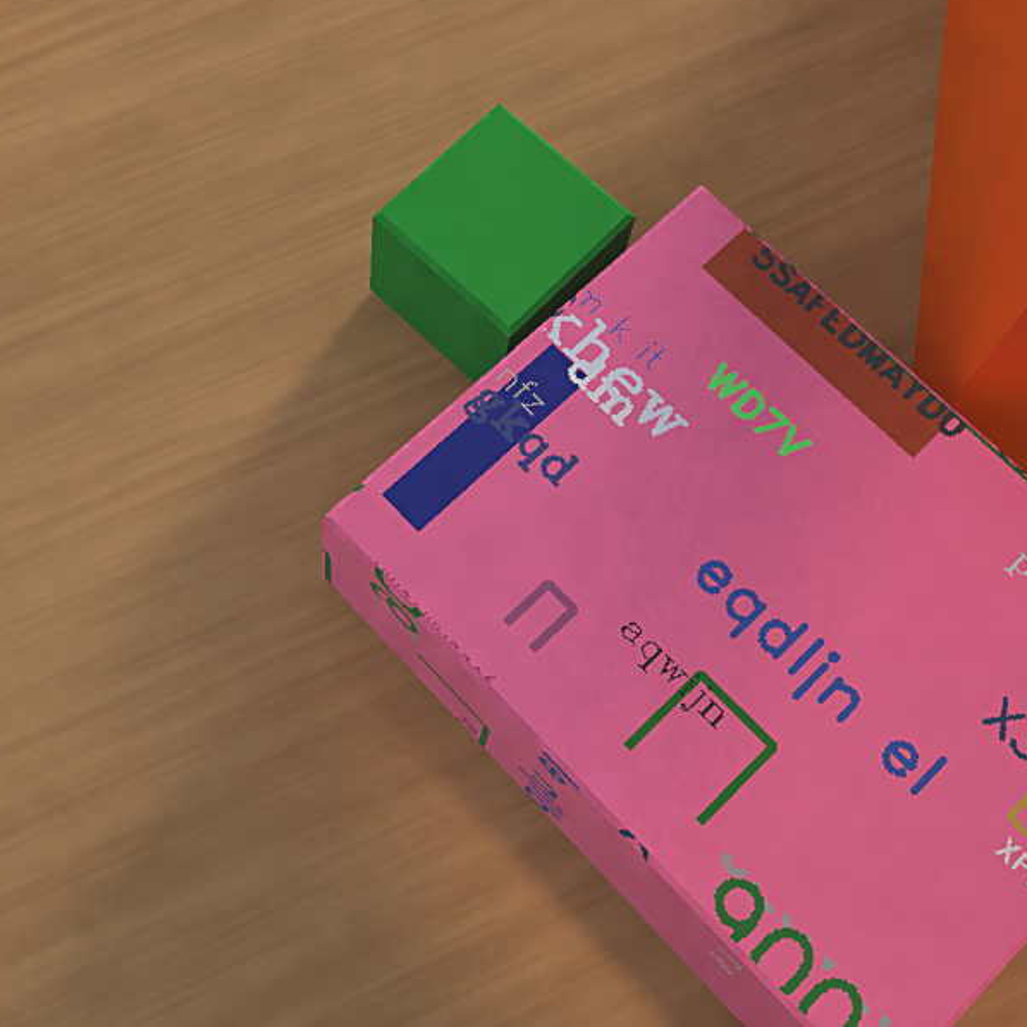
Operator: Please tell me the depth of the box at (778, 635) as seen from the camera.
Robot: Estimated at 23.8 centimetres.
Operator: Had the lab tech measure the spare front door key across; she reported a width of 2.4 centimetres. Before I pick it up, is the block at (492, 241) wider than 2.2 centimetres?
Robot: Yes.
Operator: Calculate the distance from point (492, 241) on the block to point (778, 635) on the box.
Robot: roughly 6.5 centimetres
